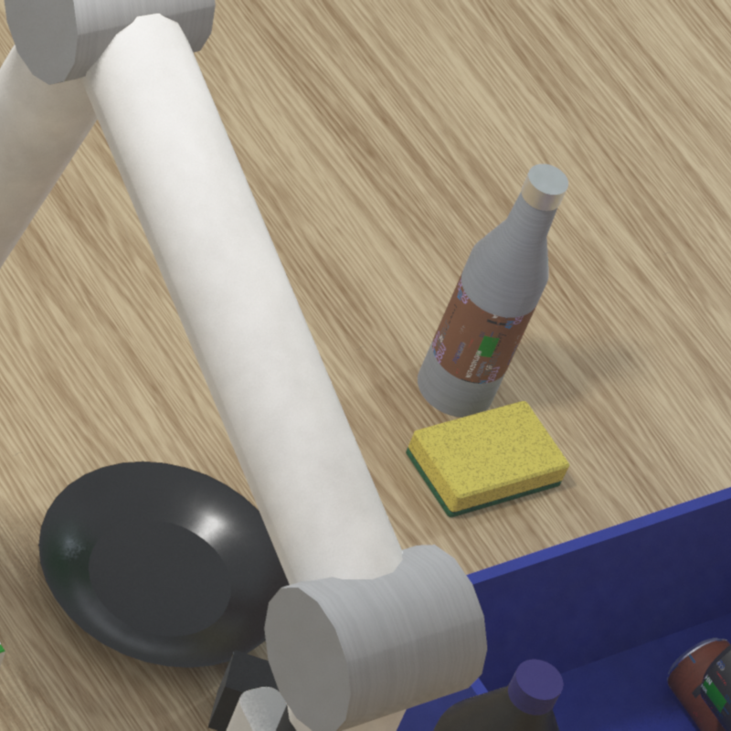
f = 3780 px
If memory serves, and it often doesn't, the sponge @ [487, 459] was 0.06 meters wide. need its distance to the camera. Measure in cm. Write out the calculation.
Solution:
Physical size ≈ 7.2 cm
Edge pixels: (474, 414), (500, 502)
Apparent size = sqrt((500 - 474)^2 + (502 - 414)^2) = 92 px
Distance from the camera = focal length * physical size / apparent size = 3780 * 7.2 / 92 = 295.8 cm
